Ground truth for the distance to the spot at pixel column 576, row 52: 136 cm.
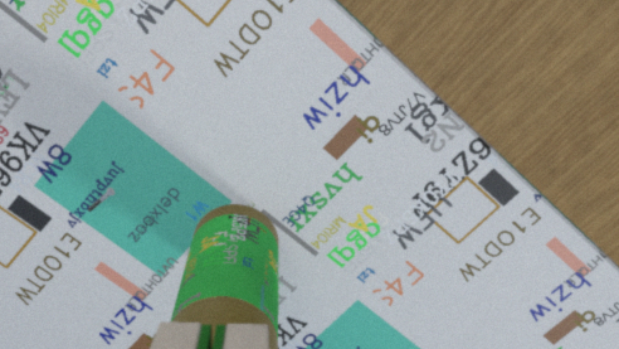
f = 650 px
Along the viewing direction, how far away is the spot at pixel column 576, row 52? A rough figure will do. 136 cm
